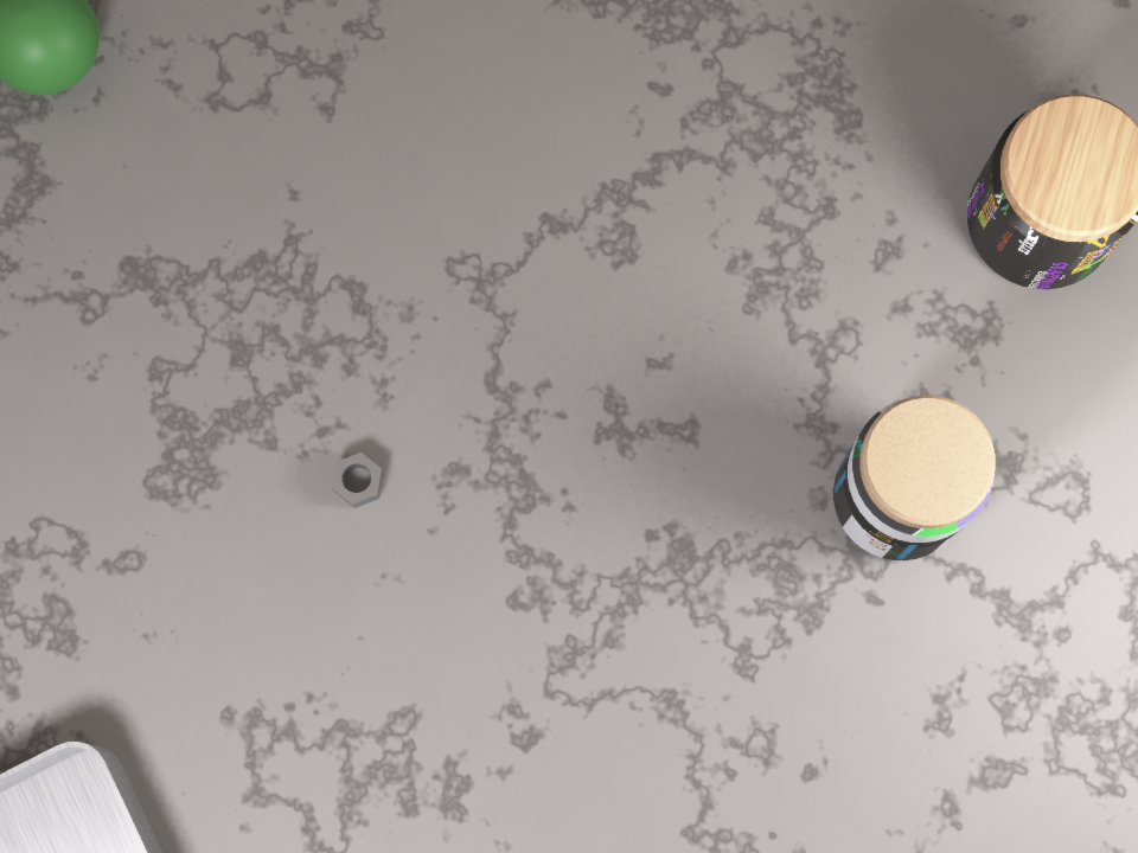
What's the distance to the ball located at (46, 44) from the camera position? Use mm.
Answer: 1194
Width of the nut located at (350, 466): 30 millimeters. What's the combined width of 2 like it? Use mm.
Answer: 60
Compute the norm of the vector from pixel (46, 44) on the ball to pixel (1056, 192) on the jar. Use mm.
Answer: 547
